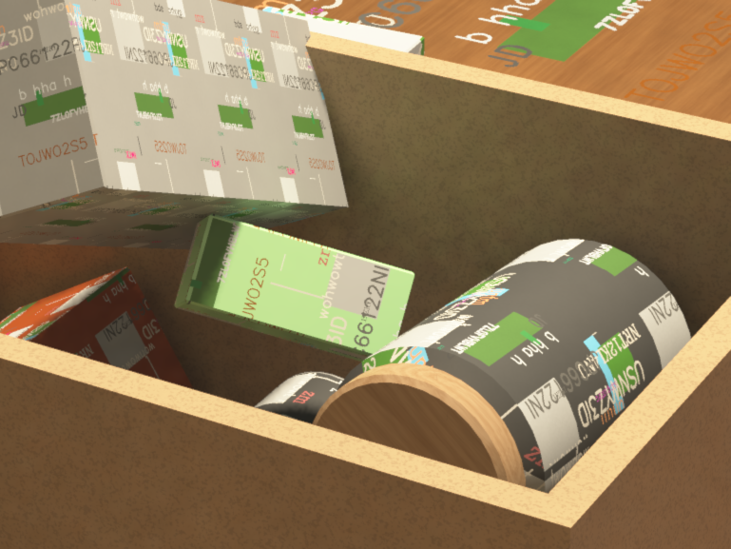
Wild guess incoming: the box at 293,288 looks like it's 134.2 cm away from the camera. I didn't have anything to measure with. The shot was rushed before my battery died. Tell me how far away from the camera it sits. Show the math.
True size ≈ 7.6 cm
Edges: (188, 259), (401, 320)
Size in pixels = √((401 - 188)² + (320 - 259)²) = 222 px
Focal length ≈ 2920 px
Distance from the camera = focal length · true size / size in pixels = 2920 · 7.6 / 222 = 100.0 cm
